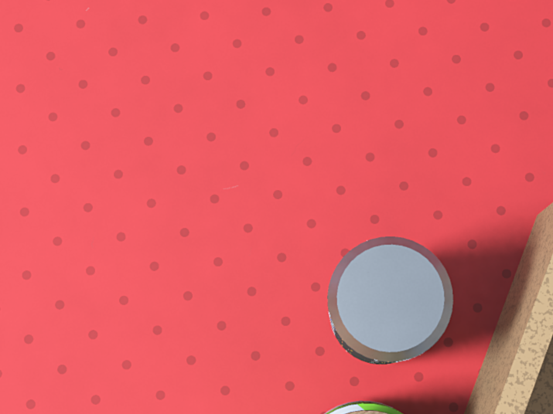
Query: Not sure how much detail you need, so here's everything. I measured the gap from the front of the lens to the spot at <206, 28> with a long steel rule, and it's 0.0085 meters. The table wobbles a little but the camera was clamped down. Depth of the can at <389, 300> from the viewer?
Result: 0.53 meters
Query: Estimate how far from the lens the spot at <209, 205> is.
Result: 0.67 meters
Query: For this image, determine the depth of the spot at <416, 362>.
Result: 0.66 meters
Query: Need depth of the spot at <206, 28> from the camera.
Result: I think there's been a mix-up: it looks like 0.69 meters, not 0.0085 meters.
